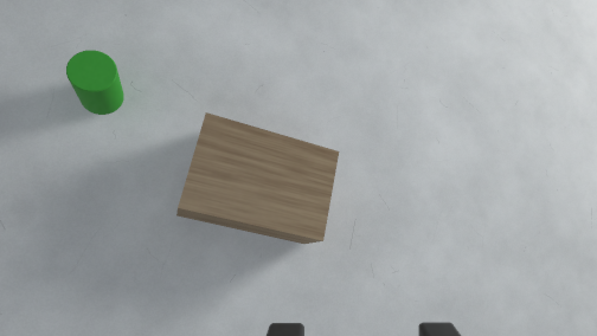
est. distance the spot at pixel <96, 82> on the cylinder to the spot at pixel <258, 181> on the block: 3.6in.
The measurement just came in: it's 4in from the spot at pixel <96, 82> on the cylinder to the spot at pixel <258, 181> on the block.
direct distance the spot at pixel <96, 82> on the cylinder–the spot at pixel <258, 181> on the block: 4in.
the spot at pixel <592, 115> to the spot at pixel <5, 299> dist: 19in.
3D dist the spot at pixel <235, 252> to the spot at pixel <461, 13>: 11.4in.
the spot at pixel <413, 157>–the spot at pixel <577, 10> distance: 10.9in.
